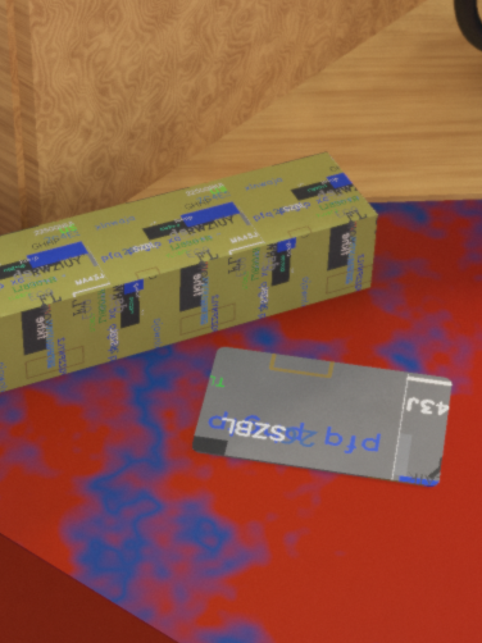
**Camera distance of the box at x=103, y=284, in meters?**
0.637 m

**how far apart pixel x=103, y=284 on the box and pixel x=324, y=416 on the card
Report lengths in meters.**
0.091 m

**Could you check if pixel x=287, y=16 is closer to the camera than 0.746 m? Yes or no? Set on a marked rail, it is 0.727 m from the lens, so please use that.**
Yes

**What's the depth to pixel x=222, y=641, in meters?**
0.547 m

